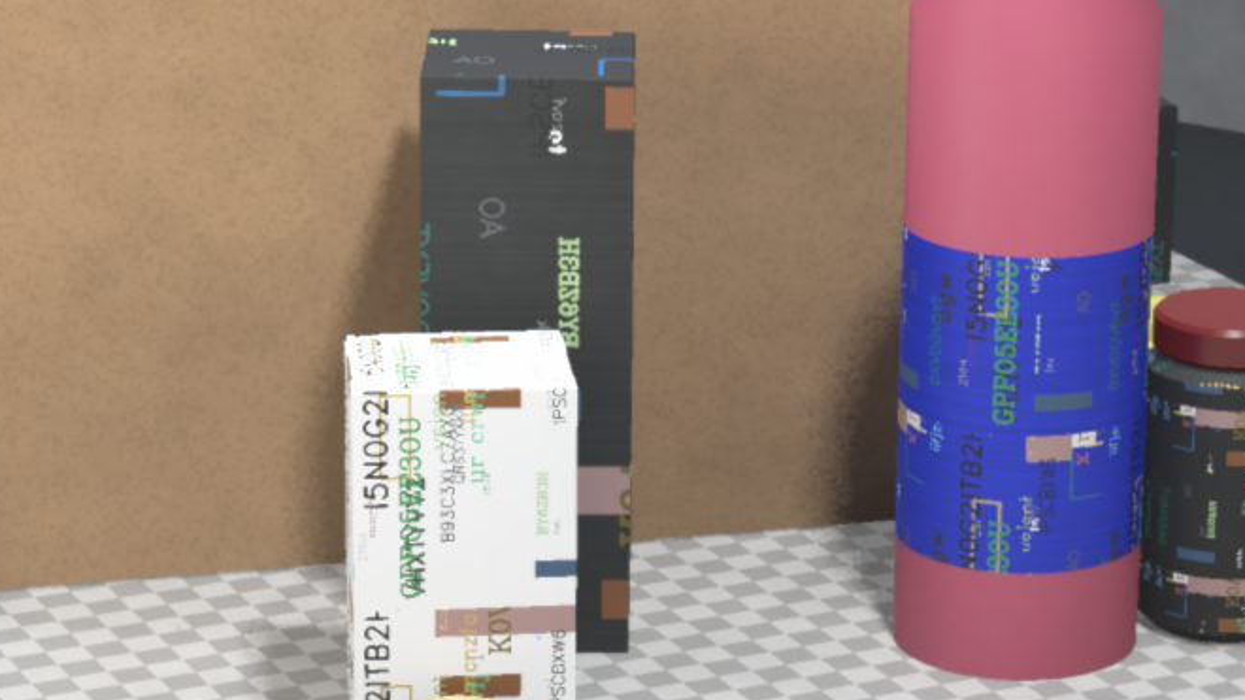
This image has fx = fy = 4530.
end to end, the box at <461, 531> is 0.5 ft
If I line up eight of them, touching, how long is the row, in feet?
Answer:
4 ft
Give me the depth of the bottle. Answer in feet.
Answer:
6.5 ft
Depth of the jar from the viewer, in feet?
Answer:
6.7 ft
